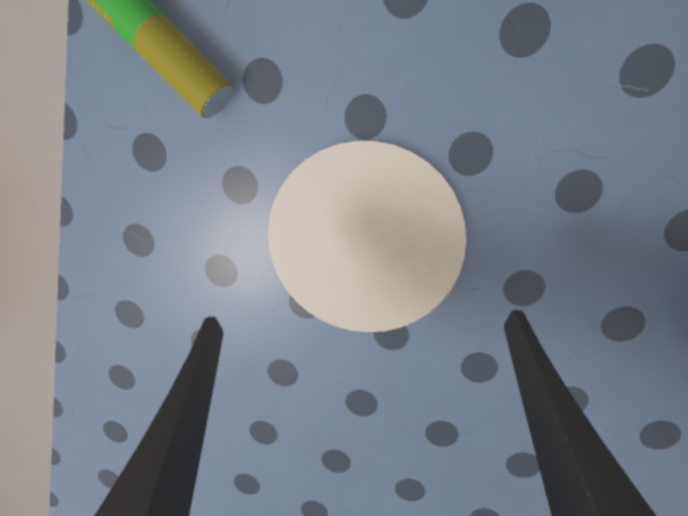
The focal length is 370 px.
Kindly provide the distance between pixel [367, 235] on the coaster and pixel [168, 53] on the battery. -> 4.9 inches
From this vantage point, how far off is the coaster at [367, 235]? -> 7.6 inches
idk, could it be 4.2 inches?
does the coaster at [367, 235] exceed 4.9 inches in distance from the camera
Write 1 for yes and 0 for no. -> 1
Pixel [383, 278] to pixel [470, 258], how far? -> 1.8 inches
